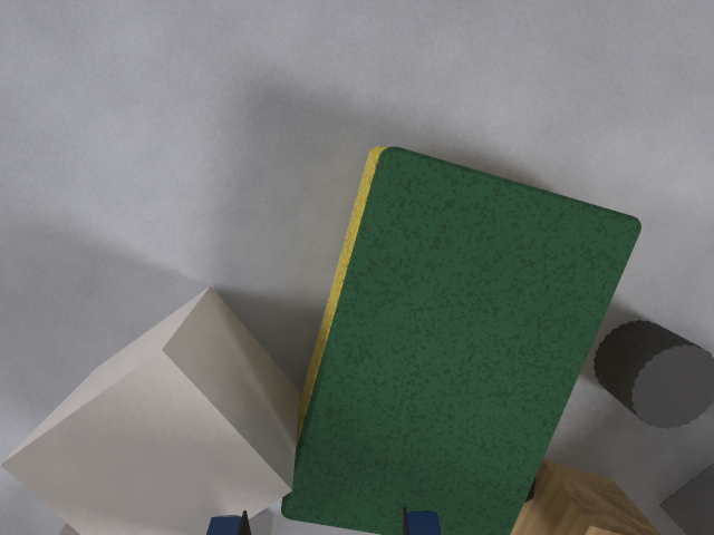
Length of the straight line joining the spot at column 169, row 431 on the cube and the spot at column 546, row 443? 10.4 cm.
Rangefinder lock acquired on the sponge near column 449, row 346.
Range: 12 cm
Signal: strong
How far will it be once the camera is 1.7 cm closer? 10.3 cm.
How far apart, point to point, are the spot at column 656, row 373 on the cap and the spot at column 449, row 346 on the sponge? 7.1 cm.
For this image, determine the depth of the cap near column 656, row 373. 14 cm.
